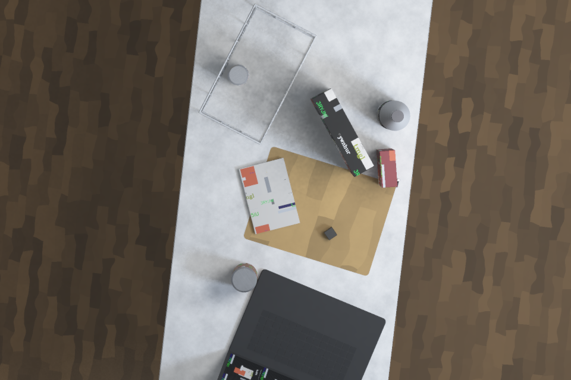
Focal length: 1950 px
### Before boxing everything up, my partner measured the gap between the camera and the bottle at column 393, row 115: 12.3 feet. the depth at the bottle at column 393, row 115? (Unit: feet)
That's 12.3 feet.

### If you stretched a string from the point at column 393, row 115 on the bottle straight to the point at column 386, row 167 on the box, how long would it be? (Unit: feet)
It comes to 0.5 feet.

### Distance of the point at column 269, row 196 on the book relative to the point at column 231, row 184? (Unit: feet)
I get 0.3 feet.

